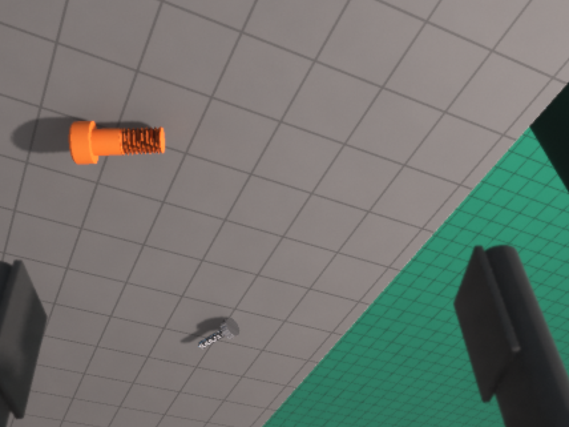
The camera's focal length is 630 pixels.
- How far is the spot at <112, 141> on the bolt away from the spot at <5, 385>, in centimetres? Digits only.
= 15.6
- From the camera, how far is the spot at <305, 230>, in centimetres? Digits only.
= 33.2
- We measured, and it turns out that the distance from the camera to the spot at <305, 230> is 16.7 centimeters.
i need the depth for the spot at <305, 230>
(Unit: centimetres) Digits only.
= 16.7
